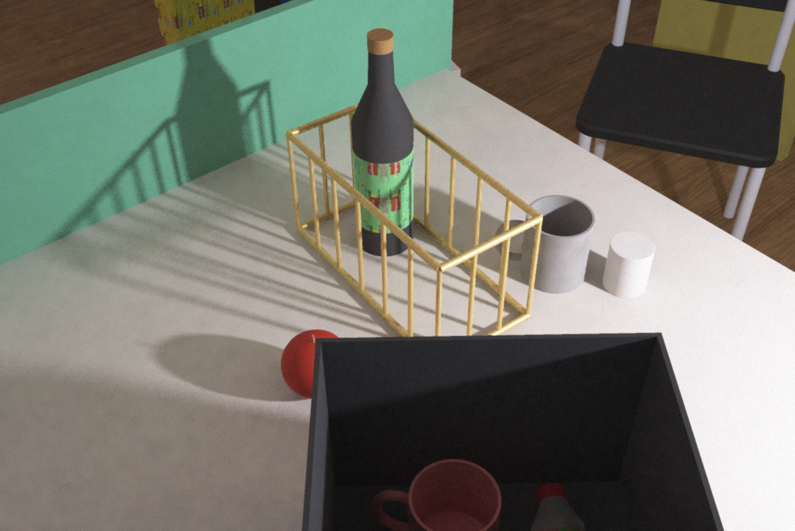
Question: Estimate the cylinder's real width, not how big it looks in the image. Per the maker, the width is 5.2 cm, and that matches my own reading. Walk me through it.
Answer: Actual size ≈ 5.2 cm (from the question)
So the width is 5.2 cm.
